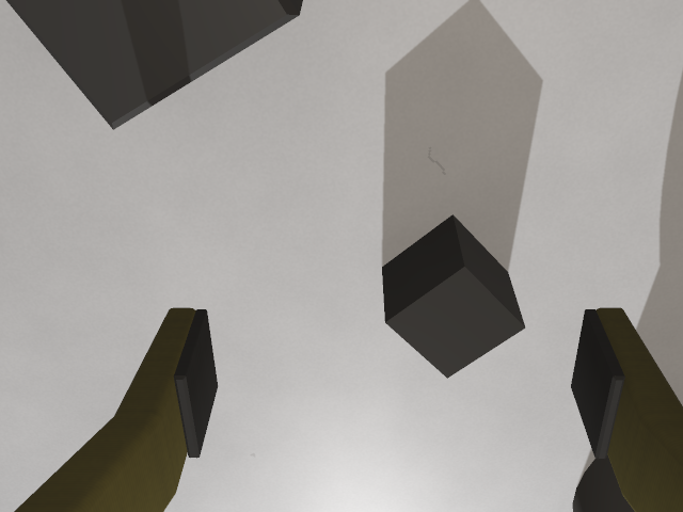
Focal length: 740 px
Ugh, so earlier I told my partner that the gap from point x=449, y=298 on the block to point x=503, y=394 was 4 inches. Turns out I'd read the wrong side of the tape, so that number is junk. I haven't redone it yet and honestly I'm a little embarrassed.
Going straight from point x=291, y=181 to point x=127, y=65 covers 2 inches.
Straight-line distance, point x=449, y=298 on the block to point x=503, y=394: 2 inches.
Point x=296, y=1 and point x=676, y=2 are 3 inches apart.
